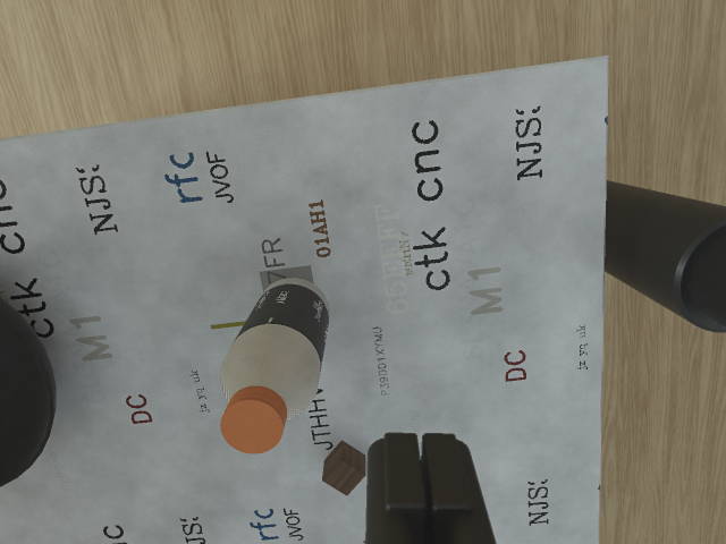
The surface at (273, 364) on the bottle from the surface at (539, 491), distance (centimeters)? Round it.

30 cm

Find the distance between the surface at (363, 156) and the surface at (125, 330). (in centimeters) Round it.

23 cm

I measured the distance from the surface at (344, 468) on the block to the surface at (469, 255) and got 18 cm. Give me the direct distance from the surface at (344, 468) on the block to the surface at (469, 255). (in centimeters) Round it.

18 cm

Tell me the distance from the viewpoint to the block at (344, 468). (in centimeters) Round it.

35 cm

